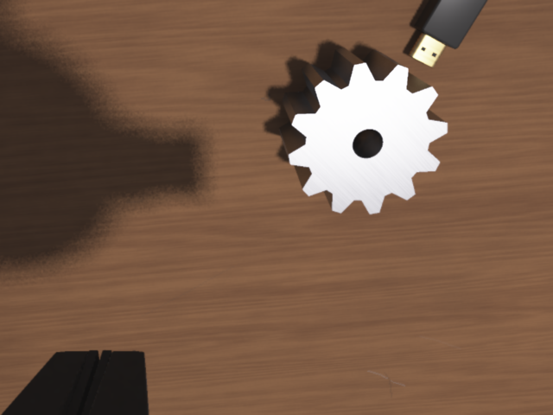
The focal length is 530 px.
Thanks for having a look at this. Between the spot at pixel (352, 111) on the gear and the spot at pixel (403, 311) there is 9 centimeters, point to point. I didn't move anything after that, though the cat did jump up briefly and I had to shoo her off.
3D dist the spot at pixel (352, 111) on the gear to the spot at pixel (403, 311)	9 centimeters
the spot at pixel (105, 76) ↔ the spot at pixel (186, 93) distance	2.3 centimeters
